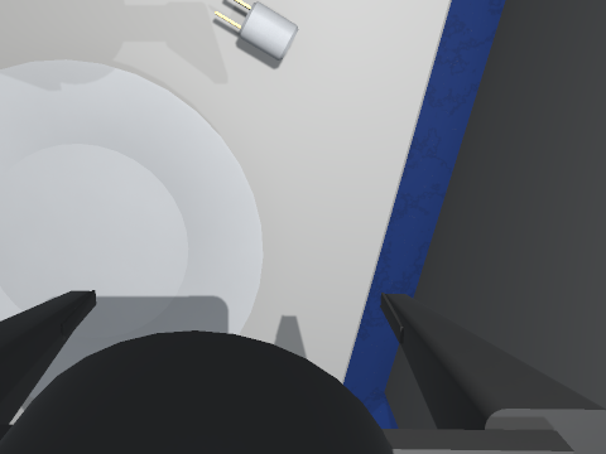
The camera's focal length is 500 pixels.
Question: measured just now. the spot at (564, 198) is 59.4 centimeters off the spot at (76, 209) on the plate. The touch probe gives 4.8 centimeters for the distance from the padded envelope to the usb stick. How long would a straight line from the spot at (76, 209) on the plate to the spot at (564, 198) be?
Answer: It's 59.4 centimeters.

